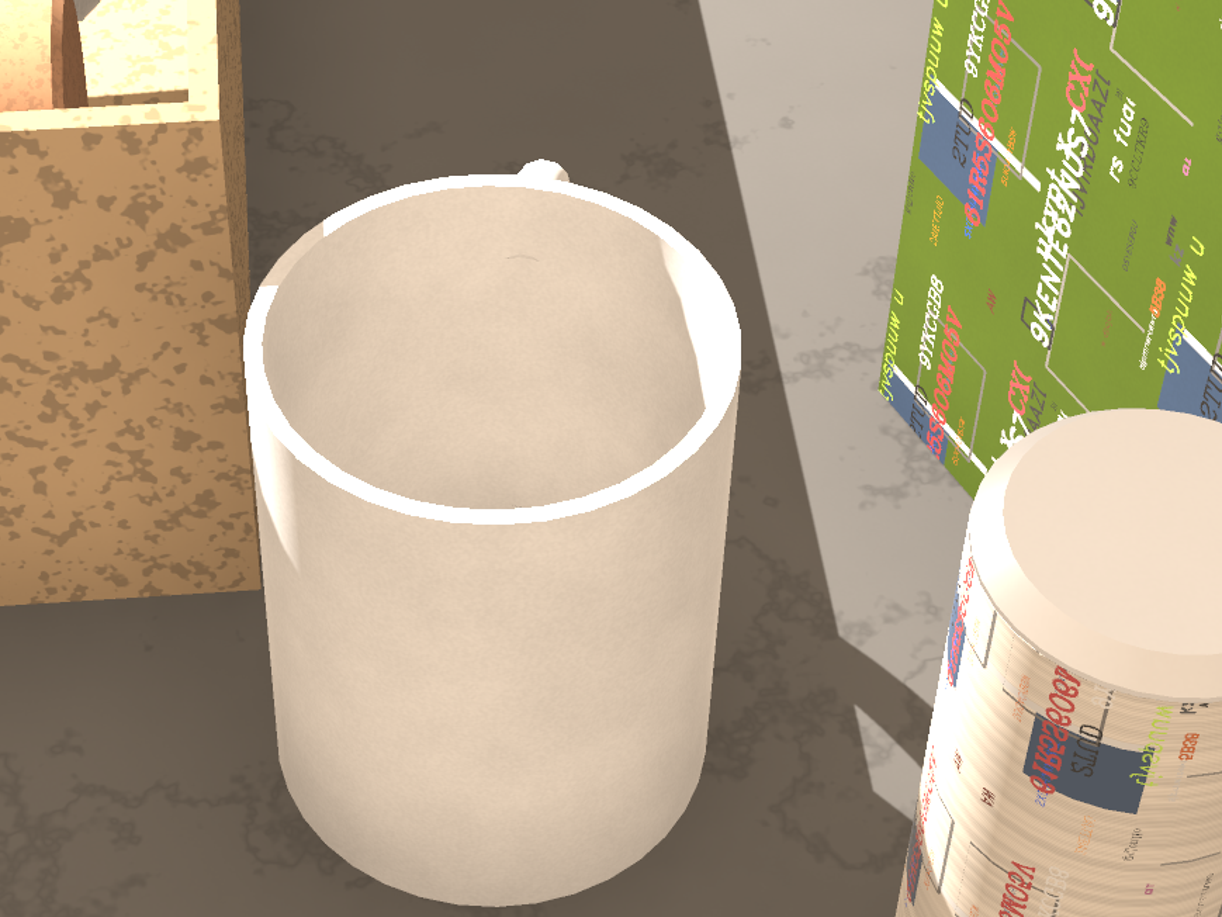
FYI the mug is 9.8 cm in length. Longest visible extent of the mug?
9.8 cm
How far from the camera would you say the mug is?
Approx. 33.8 cm
